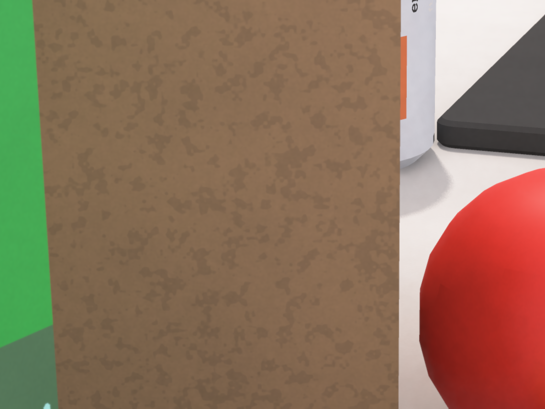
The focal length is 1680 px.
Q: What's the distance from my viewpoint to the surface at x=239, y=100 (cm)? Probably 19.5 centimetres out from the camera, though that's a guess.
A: 34.4
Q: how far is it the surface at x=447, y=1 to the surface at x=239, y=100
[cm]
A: 67.4
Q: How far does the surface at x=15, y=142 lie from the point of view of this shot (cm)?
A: 27.9
